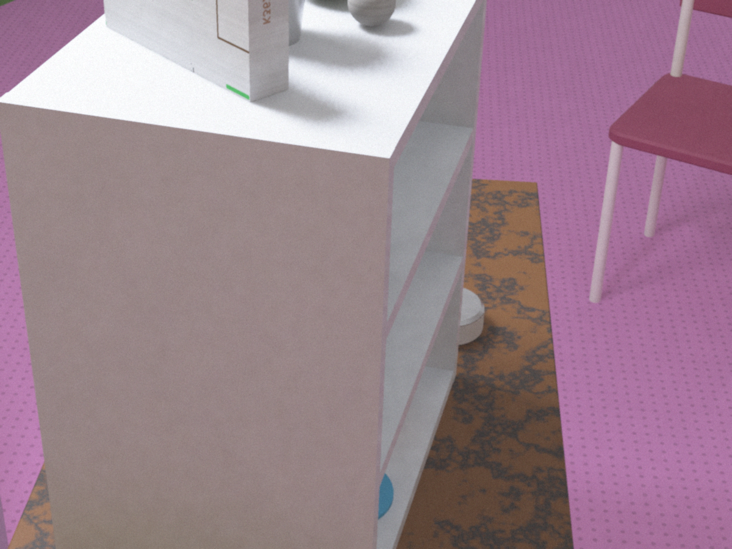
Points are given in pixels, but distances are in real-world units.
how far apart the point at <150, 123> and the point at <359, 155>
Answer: About 151 mm.
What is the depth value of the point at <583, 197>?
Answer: About 3630 mm.
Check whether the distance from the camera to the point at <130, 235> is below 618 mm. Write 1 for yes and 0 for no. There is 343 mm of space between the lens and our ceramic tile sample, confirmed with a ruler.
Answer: 0.
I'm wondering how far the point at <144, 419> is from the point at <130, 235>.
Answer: About 172 mm.
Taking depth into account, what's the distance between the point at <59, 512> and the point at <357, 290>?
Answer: About 384 mm.
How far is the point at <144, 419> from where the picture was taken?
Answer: About 1051 mm.
